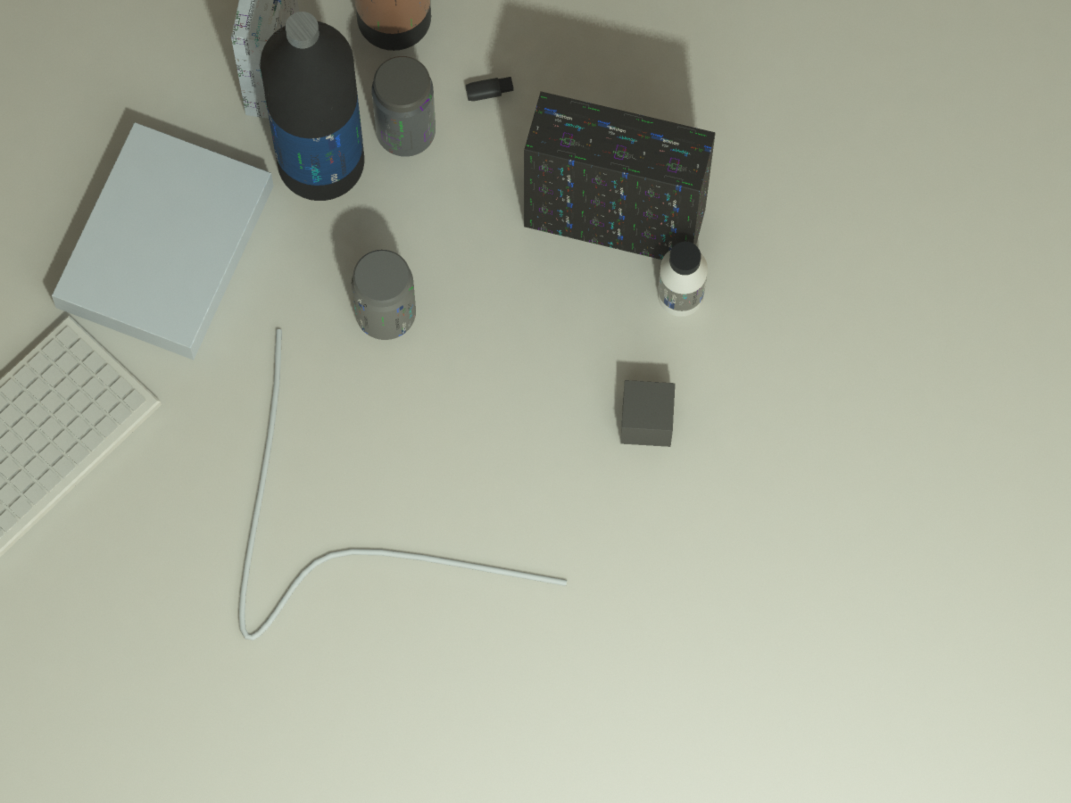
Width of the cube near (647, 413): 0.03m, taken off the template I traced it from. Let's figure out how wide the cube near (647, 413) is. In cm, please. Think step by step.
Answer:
Actual span = 3.0 cm (your figure)
So the width is 3.0 cm.
